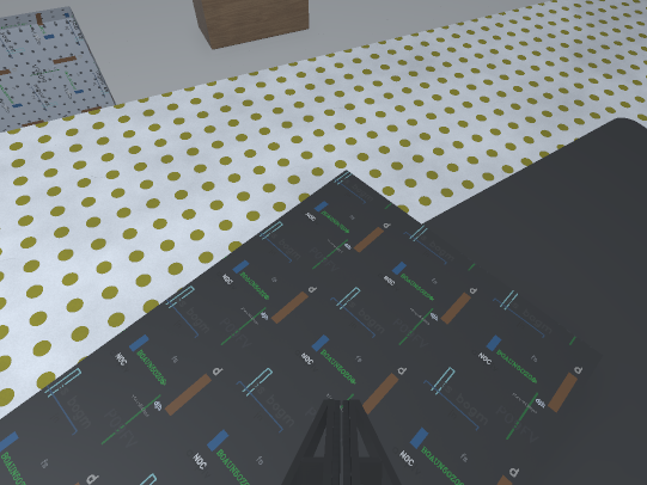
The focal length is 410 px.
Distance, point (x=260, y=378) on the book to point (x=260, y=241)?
~7.2 cm
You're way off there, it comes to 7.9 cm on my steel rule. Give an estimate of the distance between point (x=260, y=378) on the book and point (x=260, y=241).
7.9 cm, as you mentioned.
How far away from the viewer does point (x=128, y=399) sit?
The camera is 18.7 cm from point (x=128, y=399).
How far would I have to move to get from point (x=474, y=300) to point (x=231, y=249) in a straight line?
I get 14.6 cm.
